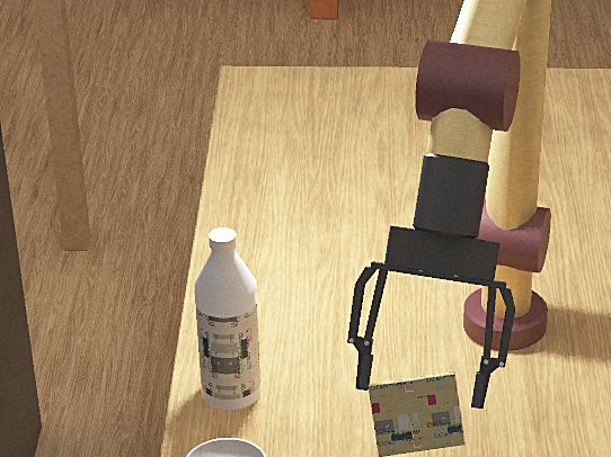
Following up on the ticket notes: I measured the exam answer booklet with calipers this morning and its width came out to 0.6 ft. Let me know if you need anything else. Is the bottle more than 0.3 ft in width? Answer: No.
